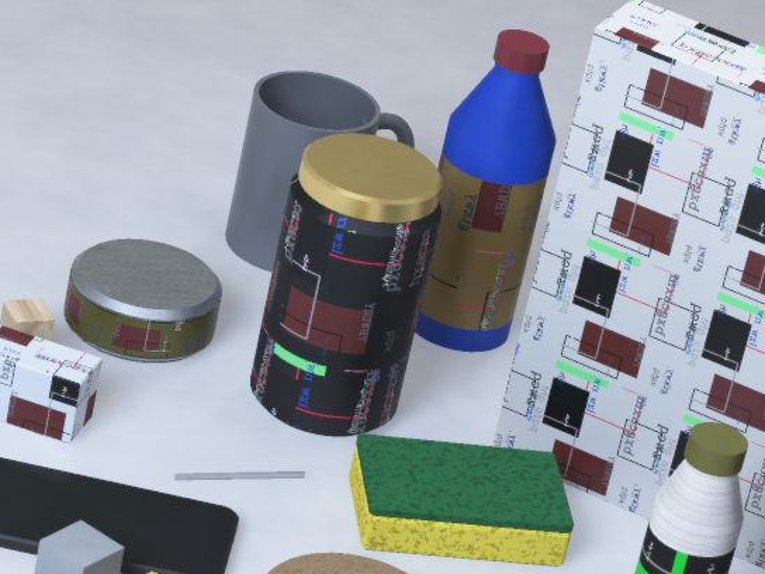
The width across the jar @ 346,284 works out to 0.08 m.
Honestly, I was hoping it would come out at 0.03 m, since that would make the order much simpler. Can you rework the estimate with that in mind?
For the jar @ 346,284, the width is 0.08 m.
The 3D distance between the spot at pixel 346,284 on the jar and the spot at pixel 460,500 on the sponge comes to 0.13 m.
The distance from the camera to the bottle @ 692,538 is 1.73 m.
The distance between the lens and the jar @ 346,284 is 1.85 m.
